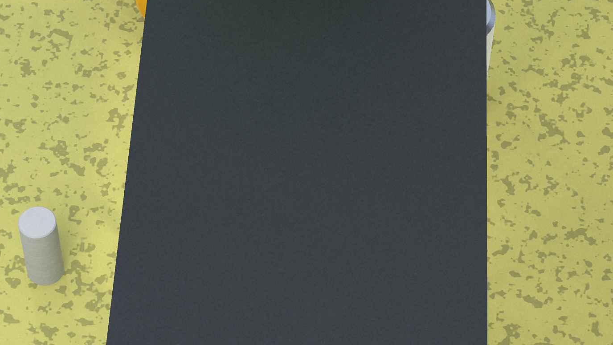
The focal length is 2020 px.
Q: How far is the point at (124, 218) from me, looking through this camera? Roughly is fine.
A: 94 cm.
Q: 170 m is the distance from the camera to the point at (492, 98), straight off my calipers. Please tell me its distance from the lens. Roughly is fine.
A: About 170 cm, going by the photo. Is 170 m a typo?
